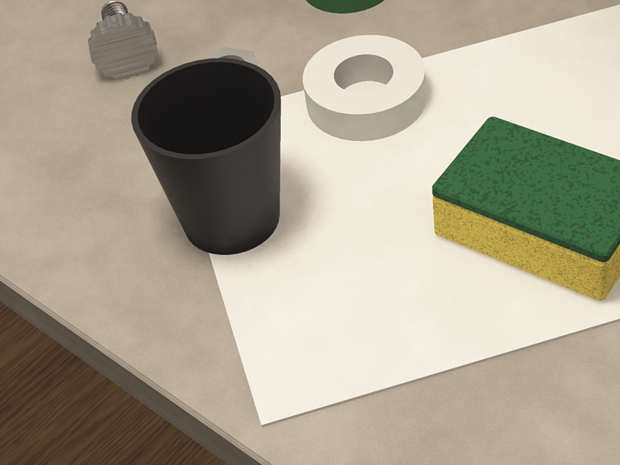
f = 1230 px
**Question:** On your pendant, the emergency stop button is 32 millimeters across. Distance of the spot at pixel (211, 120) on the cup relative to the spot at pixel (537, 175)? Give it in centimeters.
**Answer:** The 3D distance between the spot at pixel (211, 120) on the cup and the spot at pixel (537, 175) comes to 16.1 centimetres.

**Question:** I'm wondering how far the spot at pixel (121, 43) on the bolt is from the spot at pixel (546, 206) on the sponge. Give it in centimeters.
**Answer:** Going straight from the spot at pixel (546, 206) on the sponge to the spot at pixel (121, 43) on the bolt covers 26.9 centimetres.

